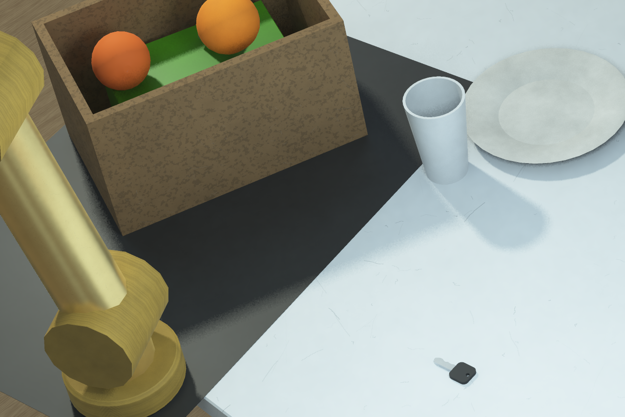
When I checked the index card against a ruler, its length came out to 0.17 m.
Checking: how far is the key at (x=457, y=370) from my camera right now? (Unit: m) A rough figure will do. About 2.4 m.
